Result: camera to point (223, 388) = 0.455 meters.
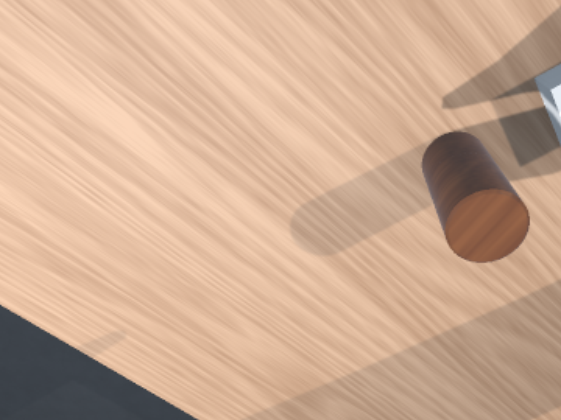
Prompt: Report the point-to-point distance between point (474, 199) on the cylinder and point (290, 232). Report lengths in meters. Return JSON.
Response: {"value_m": 0.159}

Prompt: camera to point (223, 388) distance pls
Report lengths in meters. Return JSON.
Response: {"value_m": 0.455}

